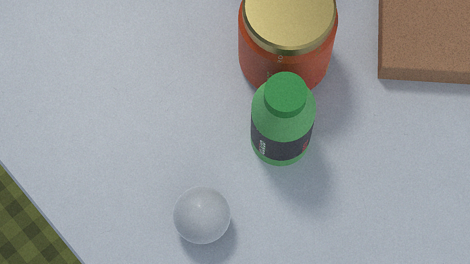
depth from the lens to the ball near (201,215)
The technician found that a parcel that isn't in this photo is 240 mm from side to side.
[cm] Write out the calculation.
True size ≈ 4.2 cm
Opposite edges: (173, 215), (230, 215)
Size in the image = 230 - 173 = 57 px
Focal length ≈ 950 px
Depth = focal length × true size / size in the image = 950 × 4.2 / 57 = 70.0 cm
